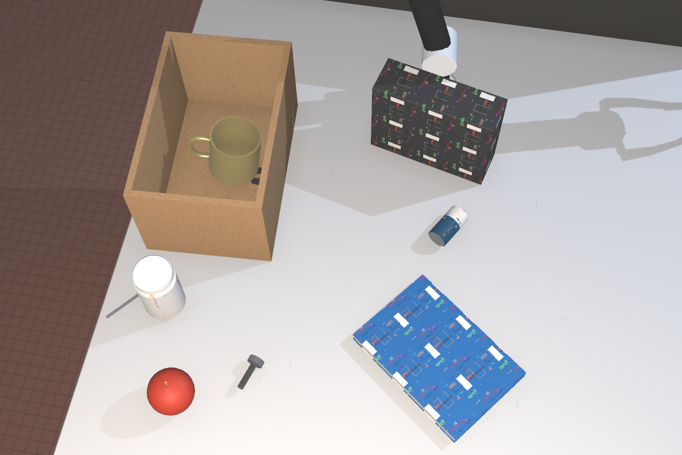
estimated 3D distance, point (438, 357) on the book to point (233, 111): 0.56 m.
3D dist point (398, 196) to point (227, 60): 0.35 m.
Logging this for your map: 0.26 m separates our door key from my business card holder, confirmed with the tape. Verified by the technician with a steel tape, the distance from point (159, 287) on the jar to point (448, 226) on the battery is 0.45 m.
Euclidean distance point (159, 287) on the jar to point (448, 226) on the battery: 0.45 m.
